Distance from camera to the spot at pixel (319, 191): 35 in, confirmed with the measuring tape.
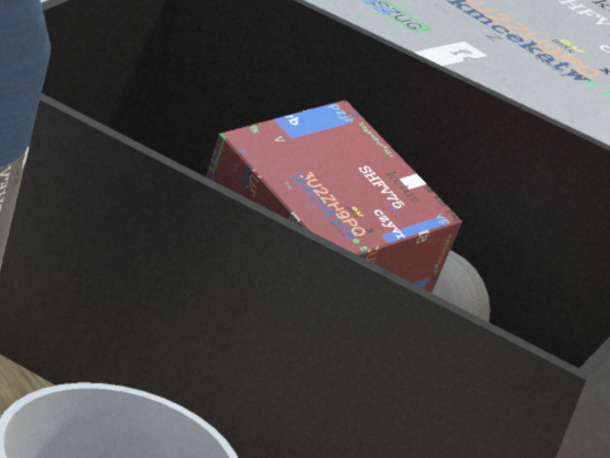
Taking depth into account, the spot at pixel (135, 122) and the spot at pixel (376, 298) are 11.6 in apart.
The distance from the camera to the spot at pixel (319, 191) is 35 in.
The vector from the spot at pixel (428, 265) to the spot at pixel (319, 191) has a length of 2.3 in.
